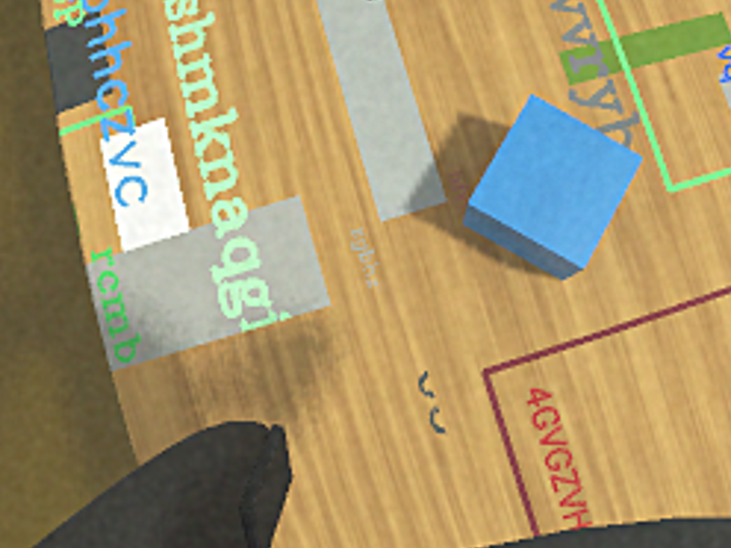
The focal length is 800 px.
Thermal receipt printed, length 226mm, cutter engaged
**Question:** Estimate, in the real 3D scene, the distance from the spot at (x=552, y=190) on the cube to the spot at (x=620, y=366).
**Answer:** 76mm

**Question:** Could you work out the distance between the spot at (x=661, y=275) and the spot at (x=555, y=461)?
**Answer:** 78mm

